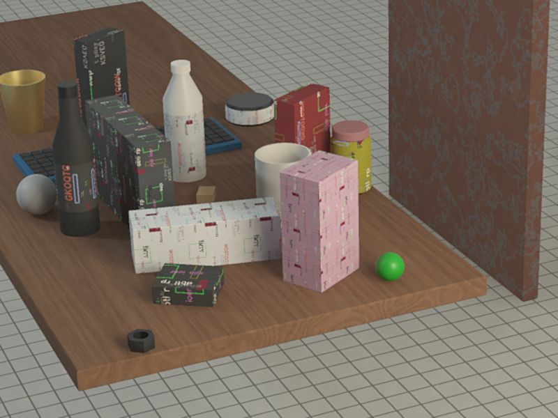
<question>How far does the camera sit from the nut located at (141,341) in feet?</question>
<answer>6.7 feet</answer>
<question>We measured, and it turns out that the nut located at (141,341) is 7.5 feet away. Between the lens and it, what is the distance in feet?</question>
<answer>7.5 feet</answer>
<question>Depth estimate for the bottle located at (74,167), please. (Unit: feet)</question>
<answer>8.5 feet</answer>
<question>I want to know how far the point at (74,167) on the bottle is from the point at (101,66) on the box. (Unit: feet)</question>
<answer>1.6 feet</answer>
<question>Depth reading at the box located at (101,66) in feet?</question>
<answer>10 feet</answer>
